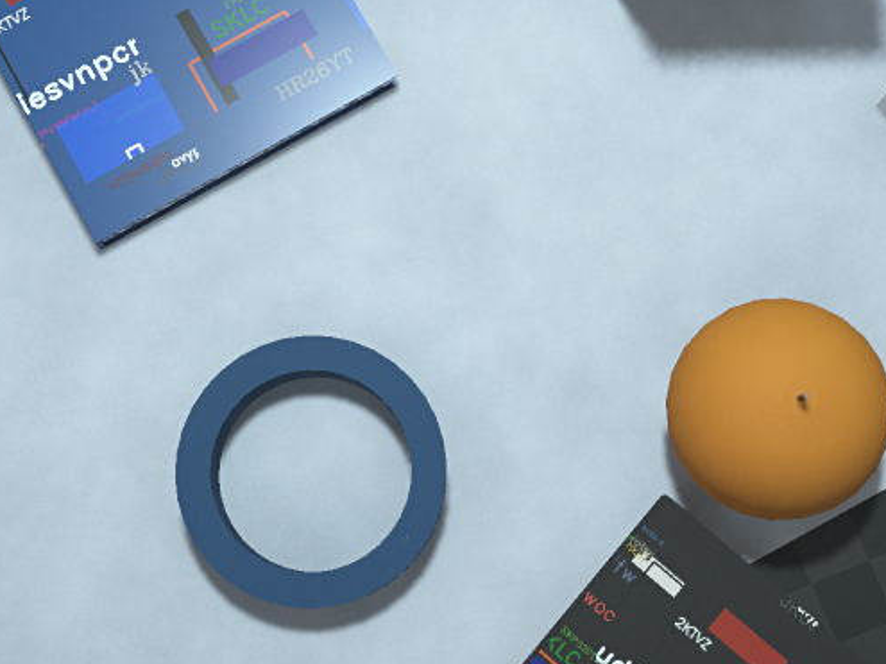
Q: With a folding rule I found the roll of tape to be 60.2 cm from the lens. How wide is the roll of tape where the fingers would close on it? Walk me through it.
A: Depth = 60.2 cm, as given
Edges: (176, 471), (446, 471)
Size in the image = 446 - 176 = 270 px
Focal length ≈ 1600 px
True size = depth · size in the image / focal length = 60.2 · 270 / 1600 = 10.2 cm
